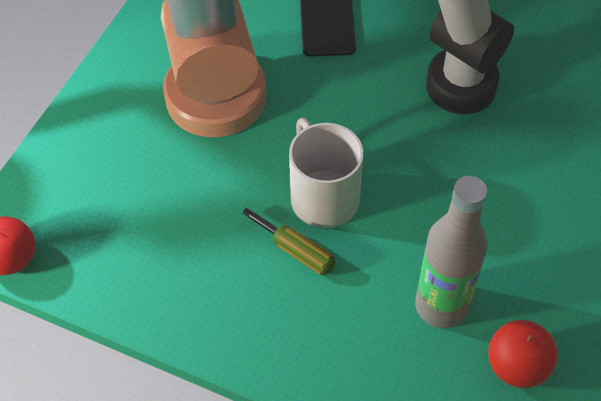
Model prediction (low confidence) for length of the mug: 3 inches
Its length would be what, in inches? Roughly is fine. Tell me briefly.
Roughly 5 inches.

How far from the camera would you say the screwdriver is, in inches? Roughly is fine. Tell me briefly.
Estimated at 43 inches.

